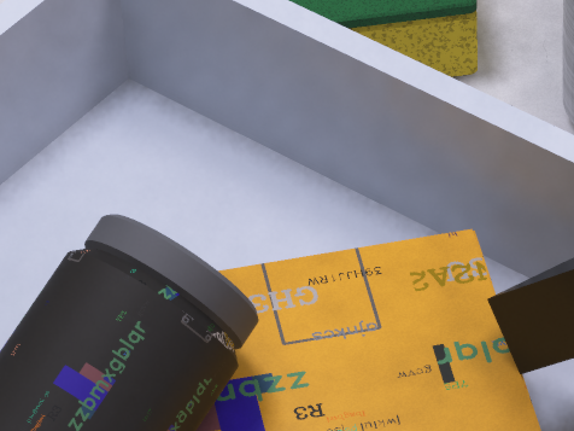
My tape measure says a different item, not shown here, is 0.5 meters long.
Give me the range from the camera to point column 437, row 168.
1.4 meters, roughly.
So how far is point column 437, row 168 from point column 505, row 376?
Around 0.12 meters.
